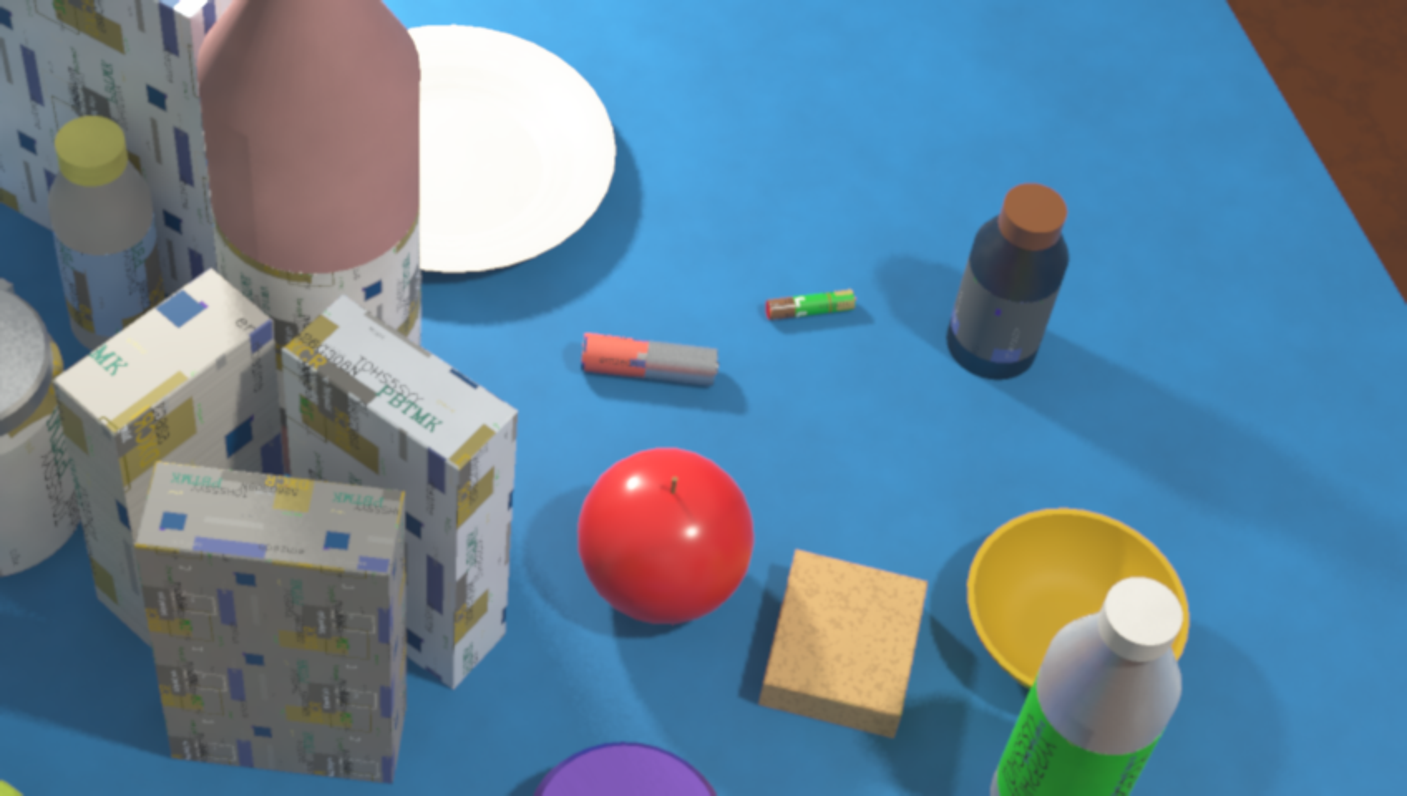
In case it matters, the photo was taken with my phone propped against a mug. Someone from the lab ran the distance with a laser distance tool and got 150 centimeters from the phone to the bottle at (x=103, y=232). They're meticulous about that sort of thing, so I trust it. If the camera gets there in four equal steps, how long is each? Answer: 37.5 centimeters.
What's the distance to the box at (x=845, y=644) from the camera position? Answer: Approx. 149.1 centimeters.
